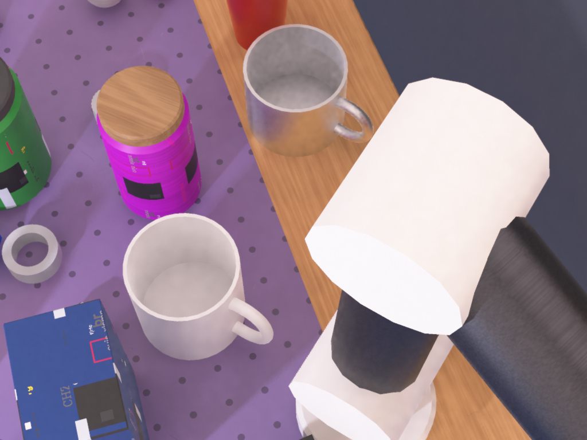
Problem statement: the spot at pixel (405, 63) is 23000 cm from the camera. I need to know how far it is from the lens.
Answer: I think there's been a mix-up: it looks like 167 cm, not 23000 cm.
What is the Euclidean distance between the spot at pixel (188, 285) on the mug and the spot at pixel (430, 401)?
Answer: around 23 cm
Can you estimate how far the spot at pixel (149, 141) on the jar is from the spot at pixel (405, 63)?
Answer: around 91 cm
